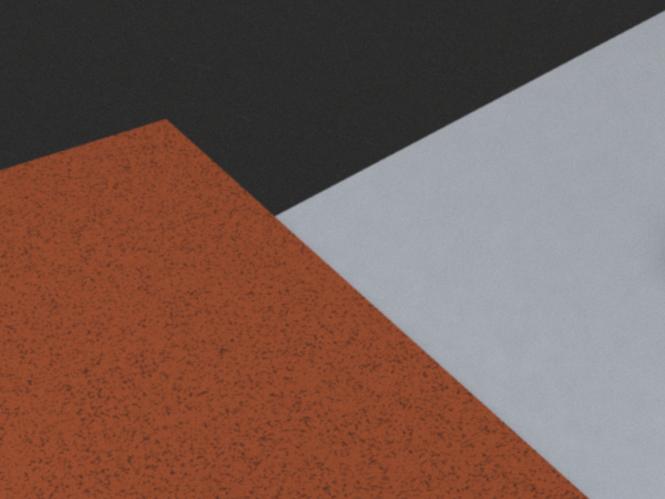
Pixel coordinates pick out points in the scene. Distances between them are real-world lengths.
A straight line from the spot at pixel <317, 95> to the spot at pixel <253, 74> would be 104 millimetres long.
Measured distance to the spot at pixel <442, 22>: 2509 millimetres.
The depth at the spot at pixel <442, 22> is 2509 millimetres.
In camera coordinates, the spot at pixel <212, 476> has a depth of 766 millimetres.
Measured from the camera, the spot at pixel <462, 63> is 2406 millimetres away.
